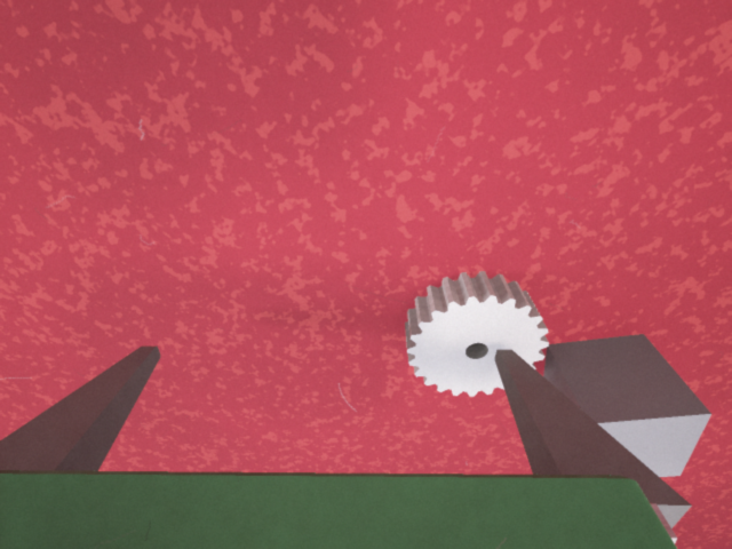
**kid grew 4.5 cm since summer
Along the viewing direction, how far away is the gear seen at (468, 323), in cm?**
10.1 cm

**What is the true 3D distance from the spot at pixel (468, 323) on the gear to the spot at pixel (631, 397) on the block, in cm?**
4.7 cm

